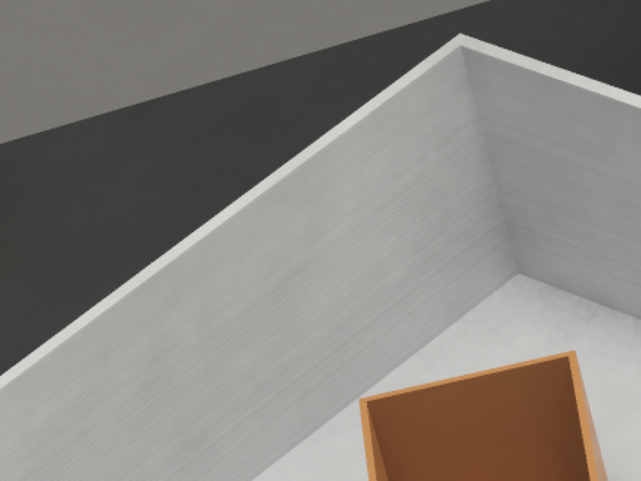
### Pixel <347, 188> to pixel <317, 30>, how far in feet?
6.5 feet.

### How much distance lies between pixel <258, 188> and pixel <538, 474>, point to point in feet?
0.5 feet.

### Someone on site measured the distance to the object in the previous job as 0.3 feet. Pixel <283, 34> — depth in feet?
14.9 feet.

